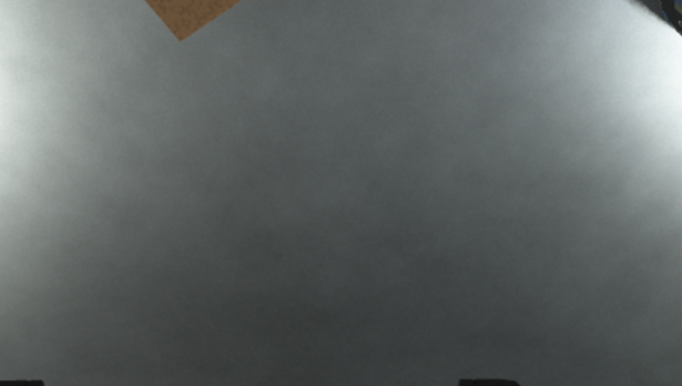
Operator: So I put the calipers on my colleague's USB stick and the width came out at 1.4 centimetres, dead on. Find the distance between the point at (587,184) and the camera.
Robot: Approximately 38.7 centimetres
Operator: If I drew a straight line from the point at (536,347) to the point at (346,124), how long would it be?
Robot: Approximately 20.7 centimetres
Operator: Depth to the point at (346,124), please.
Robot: Approximately 35 centimetres
